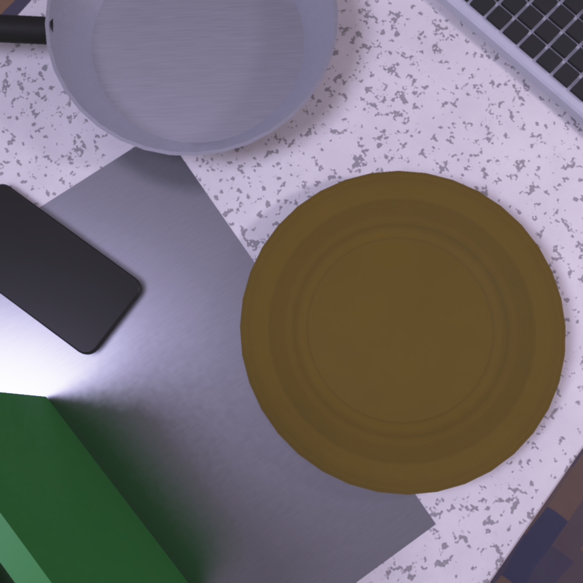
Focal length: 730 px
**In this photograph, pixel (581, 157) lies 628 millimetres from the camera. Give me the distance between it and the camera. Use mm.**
628 millimetres.

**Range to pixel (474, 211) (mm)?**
604 millimetres.

